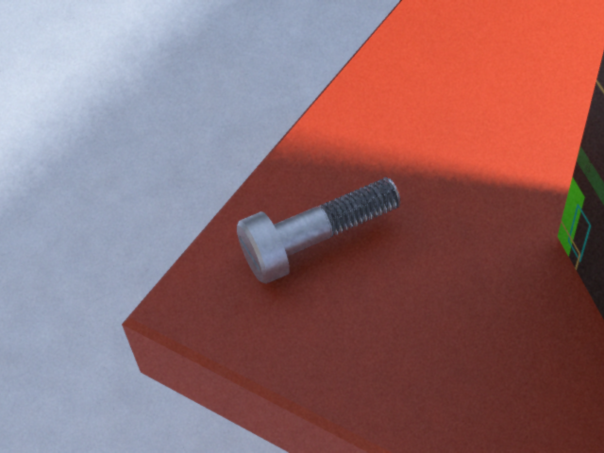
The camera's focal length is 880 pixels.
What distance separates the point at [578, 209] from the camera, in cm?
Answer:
23.4 cm
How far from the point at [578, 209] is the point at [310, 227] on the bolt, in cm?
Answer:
7.2 cm
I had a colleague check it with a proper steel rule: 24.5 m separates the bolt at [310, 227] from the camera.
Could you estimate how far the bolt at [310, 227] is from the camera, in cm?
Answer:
24.5 m can't be right. It looks like about 24.5 cm.
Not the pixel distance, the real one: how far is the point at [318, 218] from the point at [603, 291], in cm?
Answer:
7.8 cm
